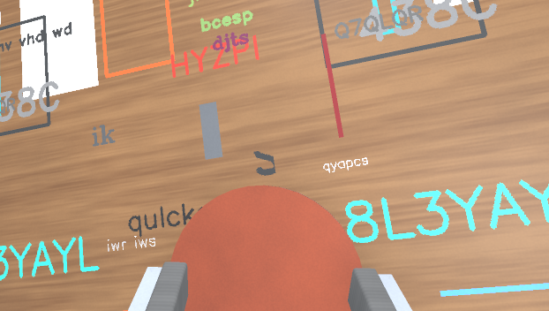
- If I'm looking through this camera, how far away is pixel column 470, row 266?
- about 141 millimetres
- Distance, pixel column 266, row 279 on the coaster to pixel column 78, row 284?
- about 100 millimetres
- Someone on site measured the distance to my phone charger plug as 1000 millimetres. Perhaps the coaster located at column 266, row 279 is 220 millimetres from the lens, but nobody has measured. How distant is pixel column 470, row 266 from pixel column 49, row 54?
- about 238 millimetres
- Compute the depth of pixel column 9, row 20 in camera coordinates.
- about 190 millimetres
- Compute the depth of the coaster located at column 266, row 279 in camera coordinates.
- about 148 millimetres
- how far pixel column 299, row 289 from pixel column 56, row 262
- about 129 millimetres
